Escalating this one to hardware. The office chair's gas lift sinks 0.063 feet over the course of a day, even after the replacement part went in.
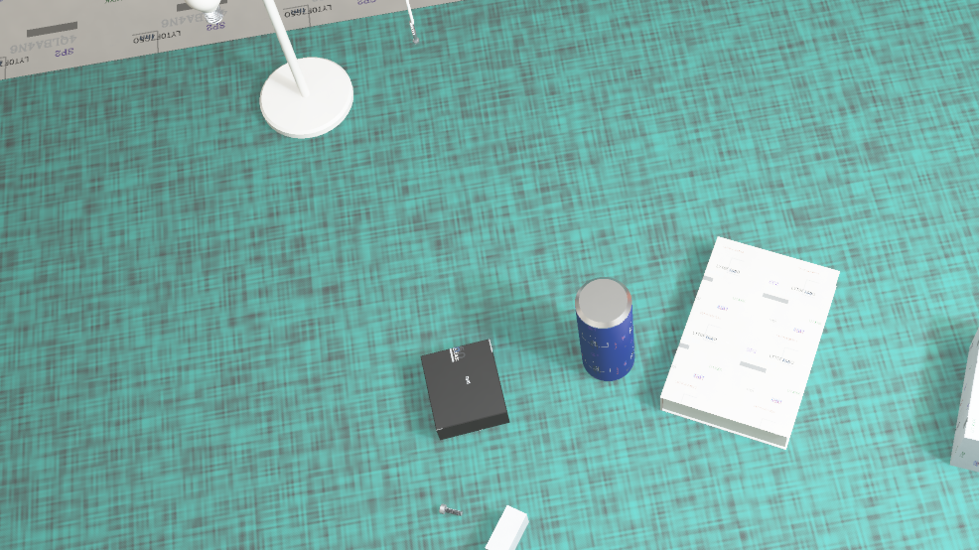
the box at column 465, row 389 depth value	4.5 feet
